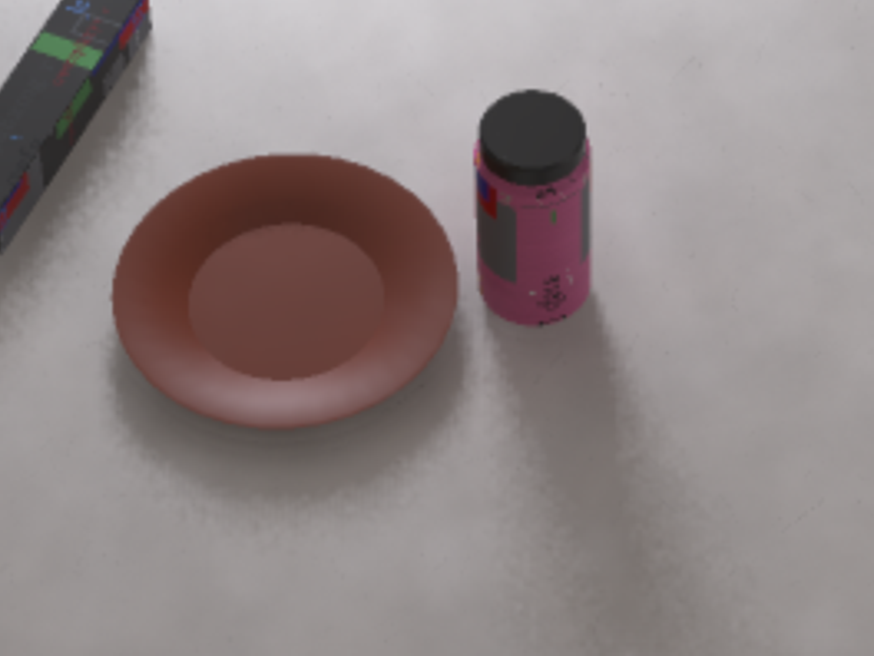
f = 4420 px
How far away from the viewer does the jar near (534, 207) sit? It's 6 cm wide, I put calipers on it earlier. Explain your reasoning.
Physical span ≈ 6.0 cm (your figure)
Edge pixels: (478, 207), (590, 207)
Span in the image = 590 - 478 = 112 px
Depth = focal length × physical span / span in the image = 4420 × 6.0 / 112 = 236.8 cm
